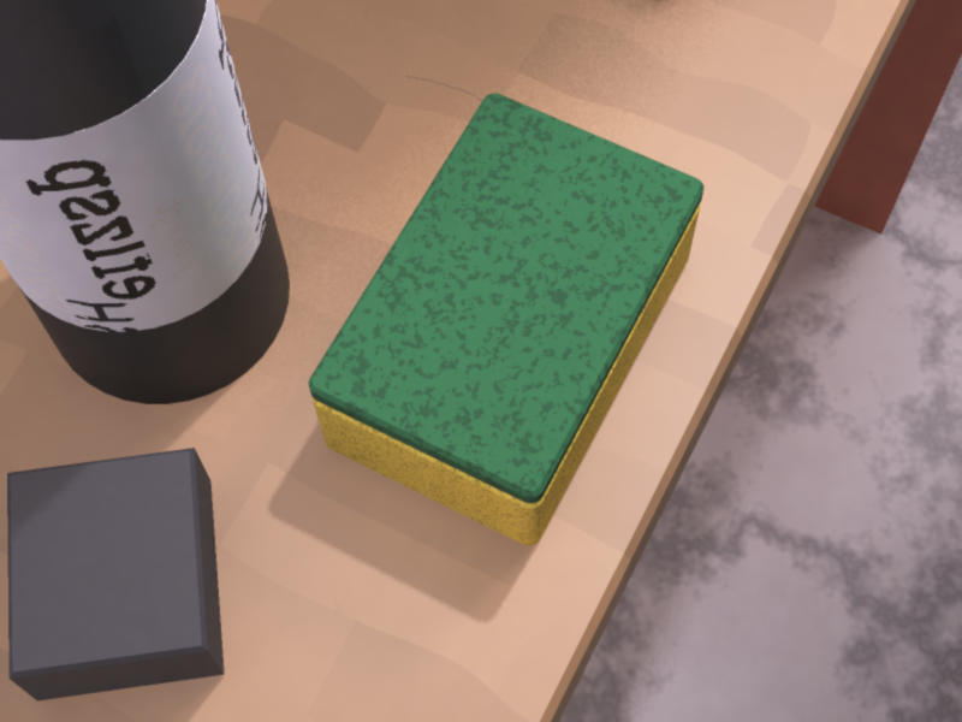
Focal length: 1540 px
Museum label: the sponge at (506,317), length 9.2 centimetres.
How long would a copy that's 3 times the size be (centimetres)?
That comes to 27.6 centimetres.
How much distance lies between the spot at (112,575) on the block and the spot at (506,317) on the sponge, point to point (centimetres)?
It comes to 10.1 centimetres.
